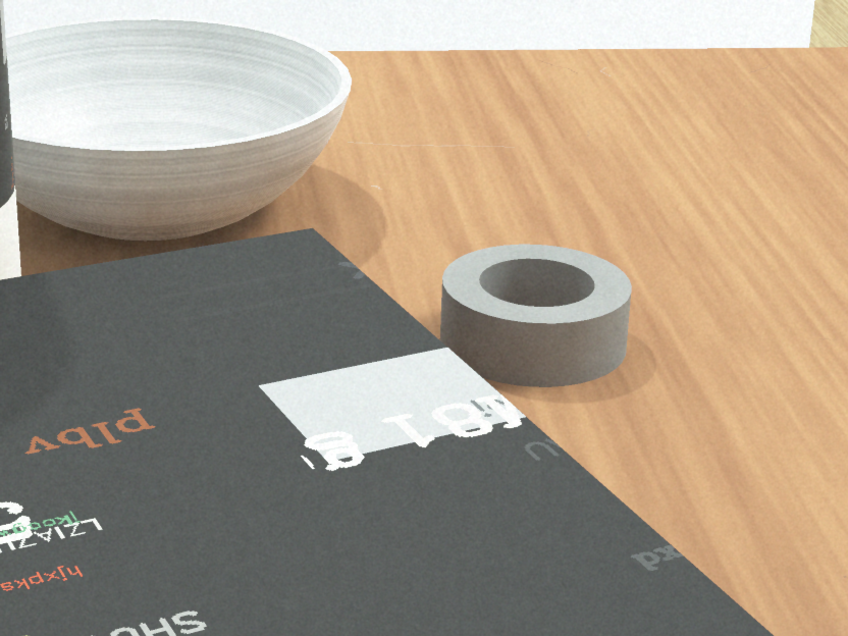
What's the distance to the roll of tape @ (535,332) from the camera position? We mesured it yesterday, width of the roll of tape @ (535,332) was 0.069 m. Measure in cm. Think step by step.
Real span ≈ 6.9 cm (from the question)
Edges: (441, 309), (628, 322)
Span in pixels = √((628 - 441)² + (322 - 309)²) = 187 px
Focal length ≈ 1940 px
Depth = focal length · real span / span in pixels = 1940 · 6.9 / 187 = 71.6 cm
